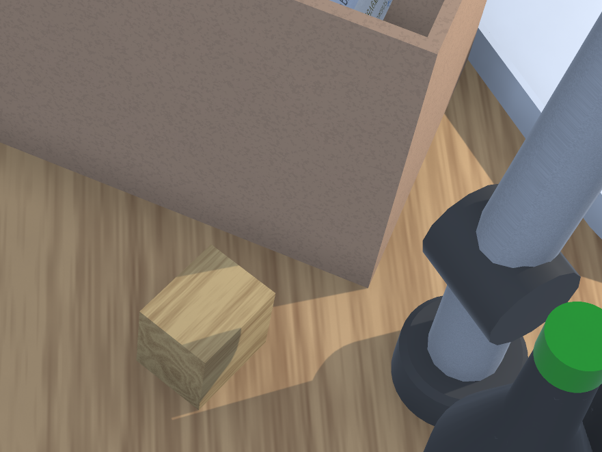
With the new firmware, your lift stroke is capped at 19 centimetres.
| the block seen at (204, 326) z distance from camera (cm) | 84 |
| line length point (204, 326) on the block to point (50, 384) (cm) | 10 |
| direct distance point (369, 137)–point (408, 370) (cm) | 14 |
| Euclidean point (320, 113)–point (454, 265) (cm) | 11 |
